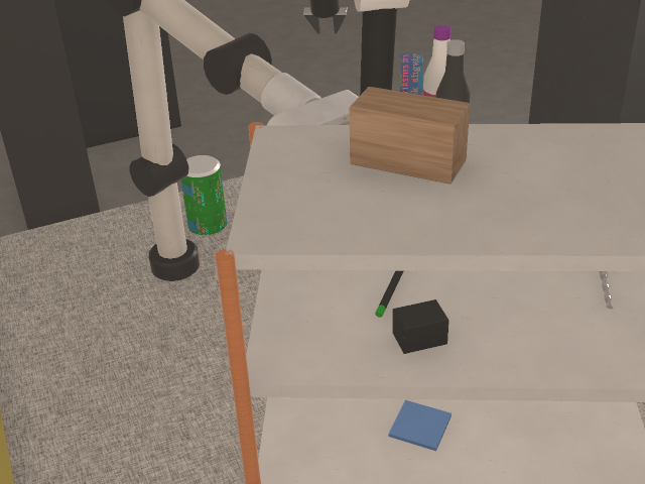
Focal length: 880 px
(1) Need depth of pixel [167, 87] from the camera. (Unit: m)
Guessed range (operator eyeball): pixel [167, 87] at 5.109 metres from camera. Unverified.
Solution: 3.142
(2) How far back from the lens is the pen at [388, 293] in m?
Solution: 0.848
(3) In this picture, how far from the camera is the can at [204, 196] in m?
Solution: 1.419
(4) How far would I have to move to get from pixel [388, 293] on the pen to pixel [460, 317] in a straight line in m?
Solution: 0.072
